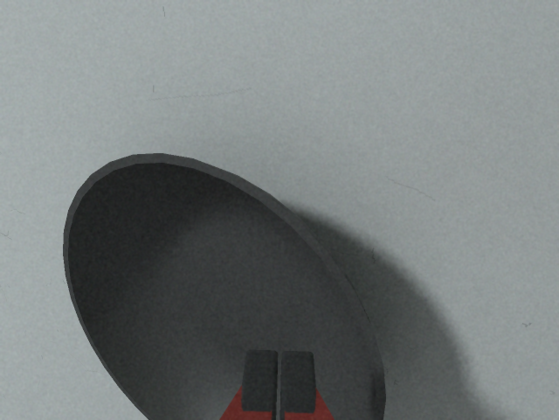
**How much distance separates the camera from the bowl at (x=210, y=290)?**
about 175 mm

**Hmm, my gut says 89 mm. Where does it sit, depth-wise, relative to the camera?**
about 175 mm

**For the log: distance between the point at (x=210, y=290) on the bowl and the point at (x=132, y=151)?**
about 67 mm

